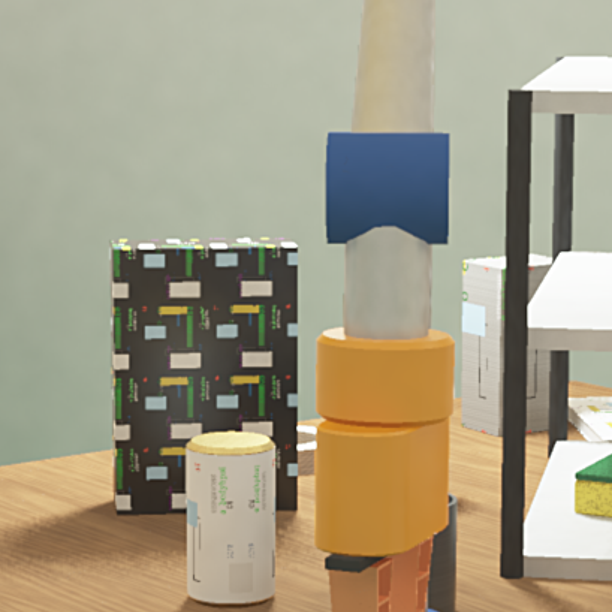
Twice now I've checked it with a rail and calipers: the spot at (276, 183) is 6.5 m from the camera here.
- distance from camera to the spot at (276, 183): 6.5 m
